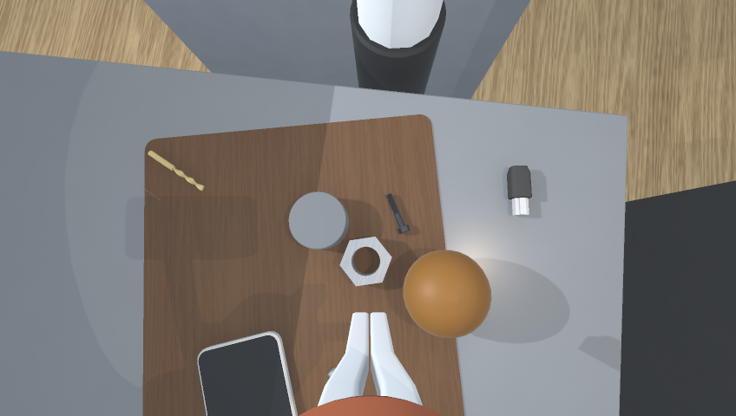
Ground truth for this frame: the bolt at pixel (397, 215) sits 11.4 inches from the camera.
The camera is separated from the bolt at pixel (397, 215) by 11.4 inches.
